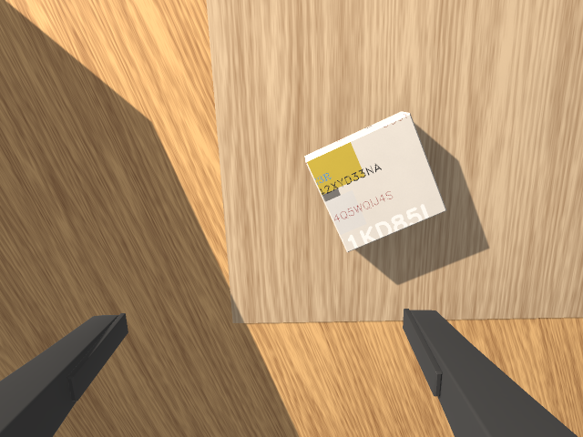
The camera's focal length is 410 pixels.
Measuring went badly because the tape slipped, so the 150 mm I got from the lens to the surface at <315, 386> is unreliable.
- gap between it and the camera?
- ~351 mm
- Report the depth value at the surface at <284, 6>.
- ~266 mm
